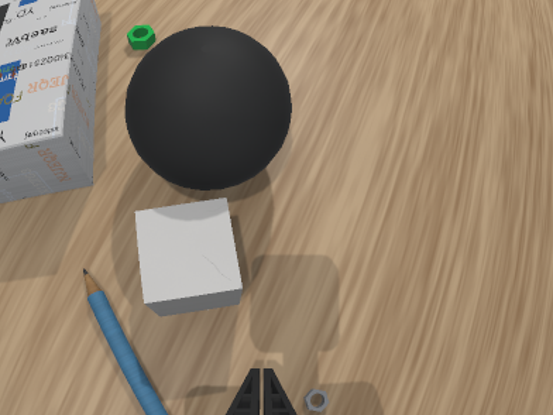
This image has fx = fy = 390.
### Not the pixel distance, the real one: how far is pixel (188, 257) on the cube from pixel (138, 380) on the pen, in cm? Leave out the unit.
6

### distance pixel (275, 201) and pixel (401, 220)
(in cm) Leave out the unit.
6.8

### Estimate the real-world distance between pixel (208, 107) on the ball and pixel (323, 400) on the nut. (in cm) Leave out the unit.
13.1

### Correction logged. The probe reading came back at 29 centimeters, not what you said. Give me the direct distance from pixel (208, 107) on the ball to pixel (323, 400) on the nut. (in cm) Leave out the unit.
29

